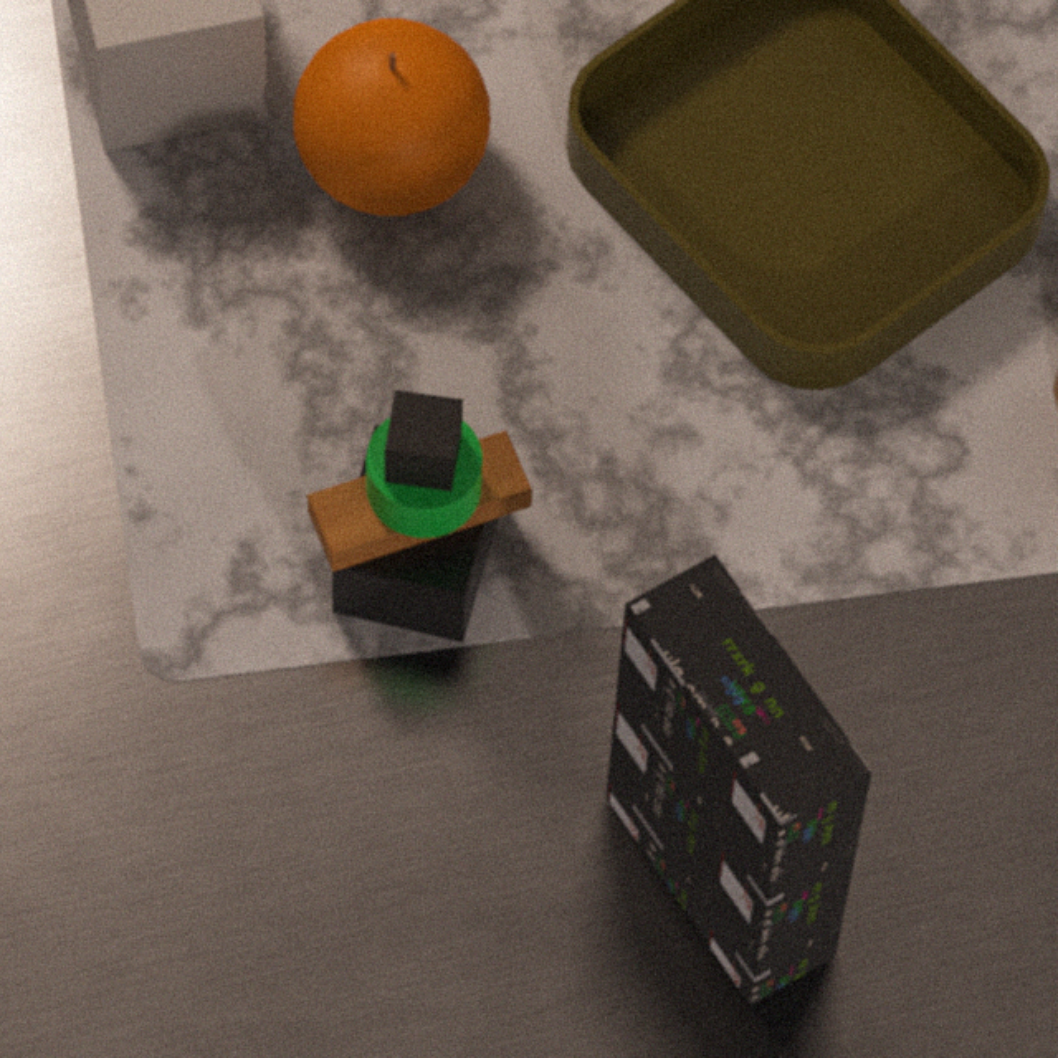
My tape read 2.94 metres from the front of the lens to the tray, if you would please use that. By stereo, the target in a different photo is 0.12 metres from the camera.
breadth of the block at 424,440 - 0.03 metres.
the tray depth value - 2.94 metres.
